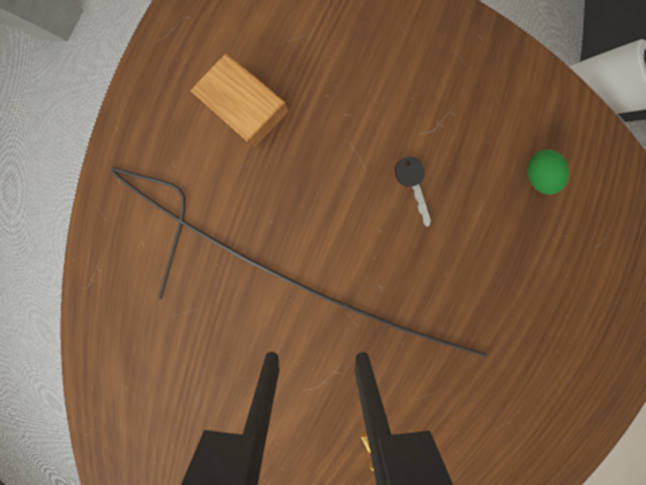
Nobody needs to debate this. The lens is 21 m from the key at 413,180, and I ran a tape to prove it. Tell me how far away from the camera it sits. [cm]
Roughly 21 centimetres. The 21 m figure must have the wrong number or unit.

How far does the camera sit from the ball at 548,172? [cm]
about 18 centimetres

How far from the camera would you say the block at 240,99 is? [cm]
about 18 centimetres

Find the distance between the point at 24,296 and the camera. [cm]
about 99 centimetres

